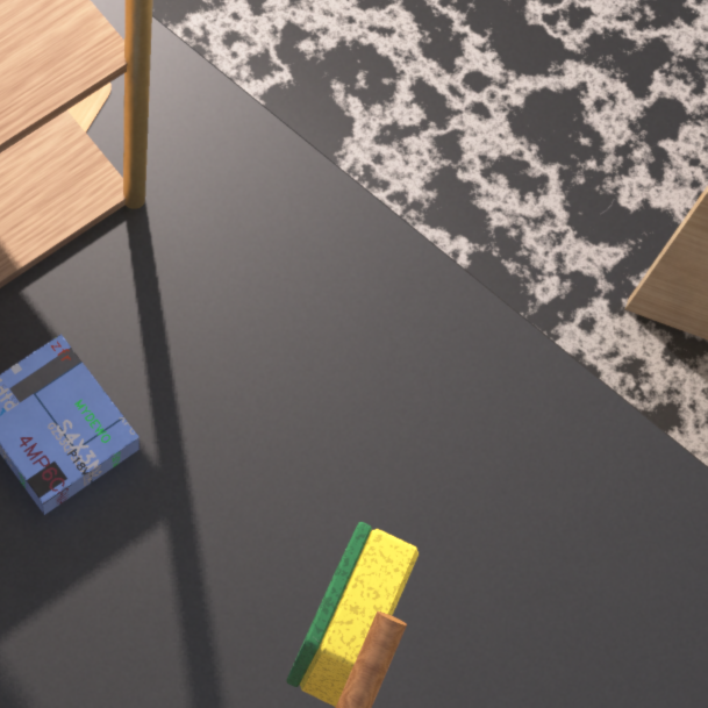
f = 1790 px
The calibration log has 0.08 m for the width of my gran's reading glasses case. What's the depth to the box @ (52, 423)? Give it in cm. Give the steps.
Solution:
Physical span ≈ 7.8 cm
Endpoints: (3, 458), (100, 388)
Span in the image = √((100 − 3)² + (458 − 388)²) = 120 px
Depth = focal length × physical span ÷ span in the image = 1790 × 7.8 ÷ 120 = 116.3 cm
